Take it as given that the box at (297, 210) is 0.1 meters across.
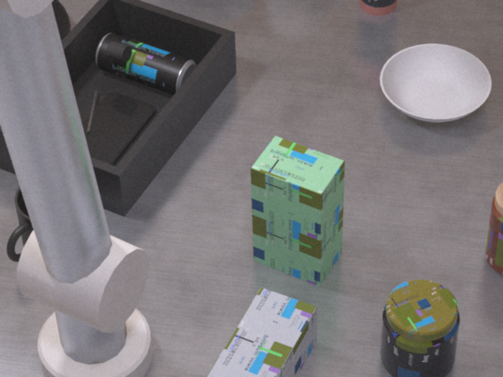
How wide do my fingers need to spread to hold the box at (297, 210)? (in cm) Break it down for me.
True span = 10.0 cm (from the question)
Answer: 10.0 cm
